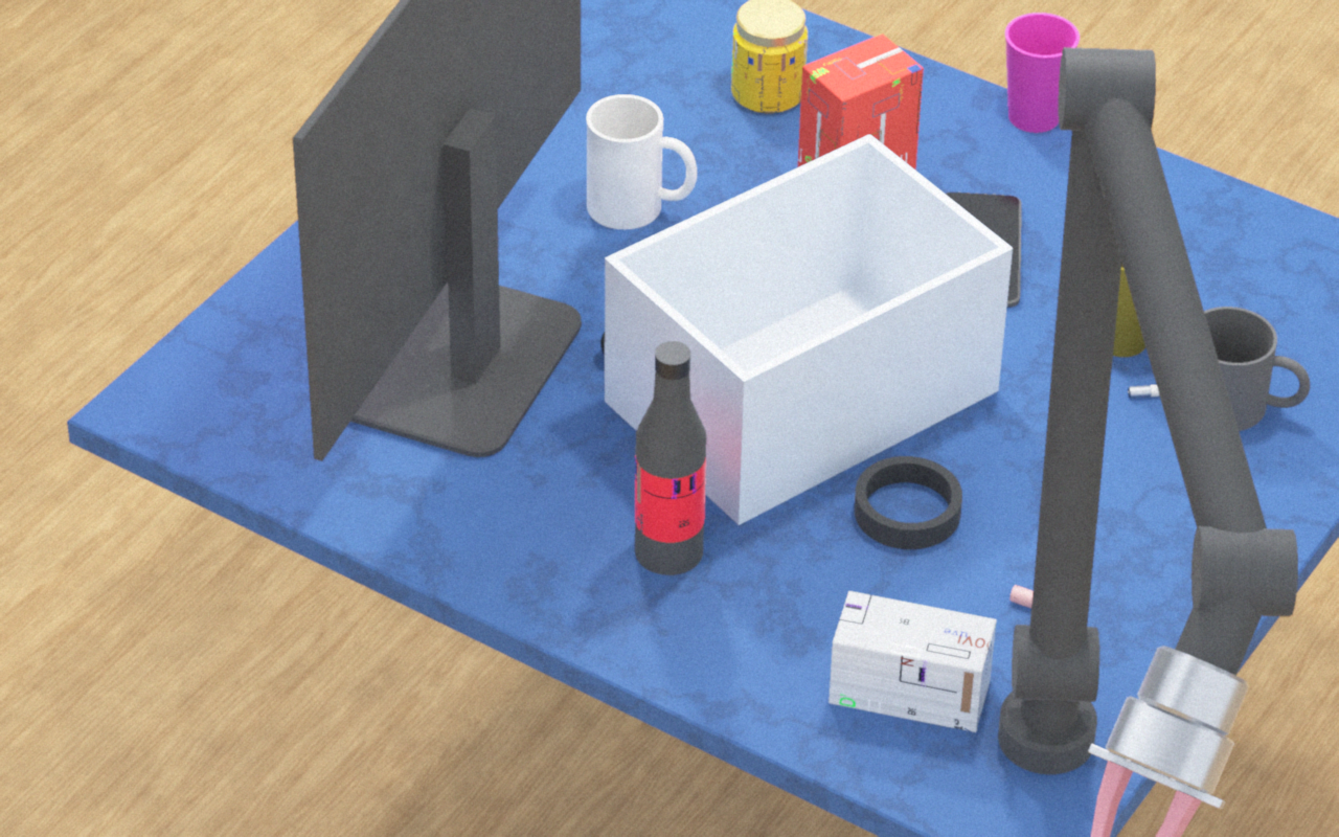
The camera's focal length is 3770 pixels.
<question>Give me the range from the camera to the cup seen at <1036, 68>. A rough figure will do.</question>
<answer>About 367 centimeters.</answer>
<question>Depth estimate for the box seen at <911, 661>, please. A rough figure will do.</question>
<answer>About 310 centimeters.</answer>
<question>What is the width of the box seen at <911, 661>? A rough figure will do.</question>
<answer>About 13 centimeters.</answer>
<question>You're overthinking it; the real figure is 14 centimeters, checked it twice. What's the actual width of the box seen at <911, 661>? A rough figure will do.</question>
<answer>14 centimeters.</answer>
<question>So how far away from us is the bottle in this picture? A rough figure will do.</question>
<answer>About 338 centimeters.</answer>
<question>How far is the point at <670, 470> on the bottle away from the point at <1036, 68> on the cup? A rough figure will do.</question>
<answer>About 76 centimeters.</answer>
